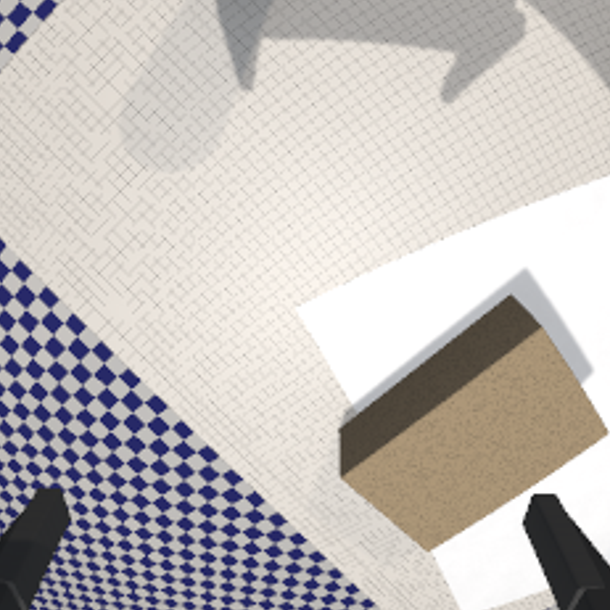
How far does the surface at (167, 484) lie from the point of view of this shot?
About 124.5 cm.
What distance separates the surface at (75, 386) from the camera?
Around 115.3 cm.
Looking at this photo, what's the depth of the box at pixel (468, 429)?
The camera is 33.9 cm from the box at pixel (468, 429).
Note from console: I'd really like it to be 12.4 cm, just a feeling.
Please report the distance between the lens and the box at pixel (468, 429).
I'd say 33.9 cm.
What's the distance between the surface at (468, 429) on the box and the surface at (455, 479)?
The distance is about 4.5 cm.
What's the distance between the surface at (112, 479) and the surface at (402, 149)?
It's about 120.4 cm.
